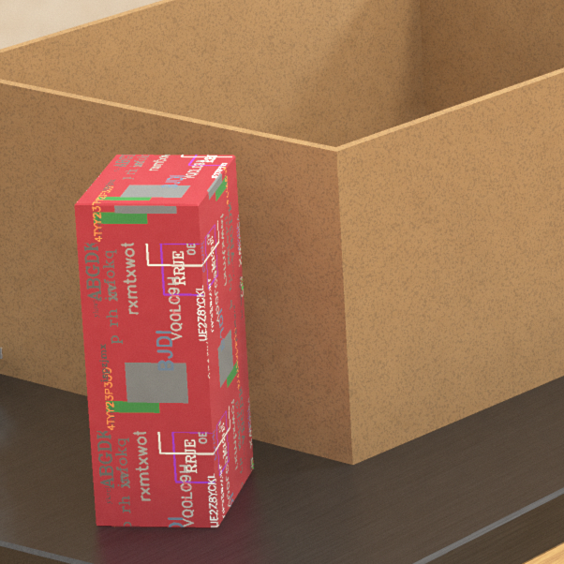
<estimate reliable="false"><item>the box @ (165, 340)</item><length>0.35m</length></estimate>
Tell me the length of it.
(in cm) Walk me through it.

Depth ≈ 238.2 cm
Endpoints: (153, 154), (175, 527)
Size in the image = √((175 - 153)² + (527 - 154)²) = 374 px
Focal length ≈ 4710 px
True size = depth · size in the image / focal length = 238.2 · 374 / 4710 = 18.9 cm
